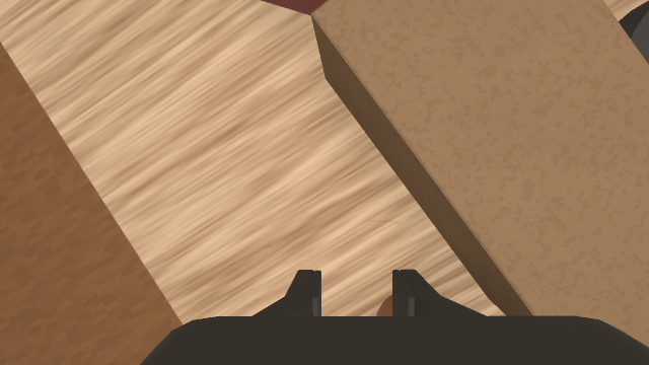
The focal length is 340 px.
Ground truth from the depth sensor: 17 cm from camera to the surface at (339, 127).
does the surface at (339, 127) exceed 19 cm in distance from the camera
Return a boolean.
false
